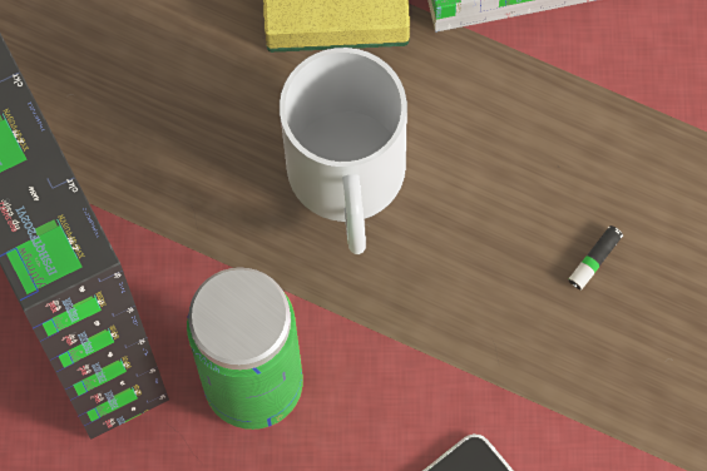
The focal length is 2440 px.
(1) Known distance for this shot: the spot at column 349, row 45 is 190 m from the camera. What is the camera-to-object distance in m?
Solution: I think there's been a mix-up: it looks like 1.55 m, not 190 m.
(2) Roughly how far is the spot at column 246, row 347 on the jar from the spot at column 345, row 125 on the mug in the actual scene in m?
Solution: Around 0.24 m.
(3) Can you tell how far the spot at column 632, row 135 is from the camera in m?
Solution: Around 1.53 m.
